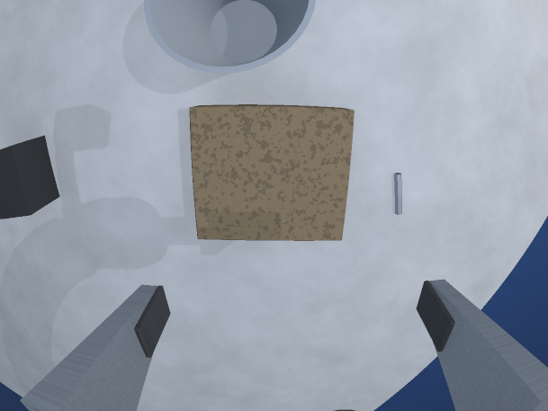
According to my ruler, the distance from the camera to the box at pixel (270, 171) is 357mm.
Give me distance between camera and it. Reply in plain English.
The box at pixel (270, 171) has a depth from the camera of 357mm.

